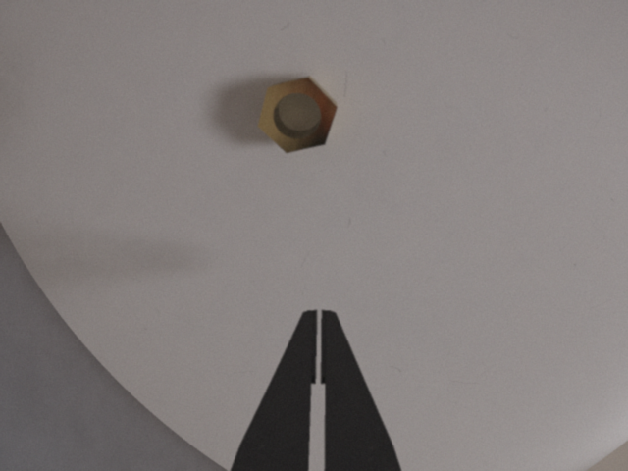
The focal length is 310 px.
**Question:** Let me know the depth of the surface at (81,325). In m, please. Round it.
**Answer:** It's about 0.15 m away.

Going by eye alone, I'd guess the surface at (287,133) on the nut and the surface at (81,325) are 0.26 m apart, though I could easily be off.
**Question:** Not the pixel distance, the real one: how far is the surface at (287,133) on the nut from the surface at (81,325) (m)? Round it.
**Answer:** About 0.18 m.

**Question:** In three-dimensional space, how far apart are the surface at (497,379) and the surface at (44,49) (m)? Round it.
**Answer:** approx 0.29 m

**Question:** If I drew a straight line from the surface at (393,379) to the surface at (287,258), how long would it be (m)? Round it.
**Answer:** They're about 0.1 m apart.

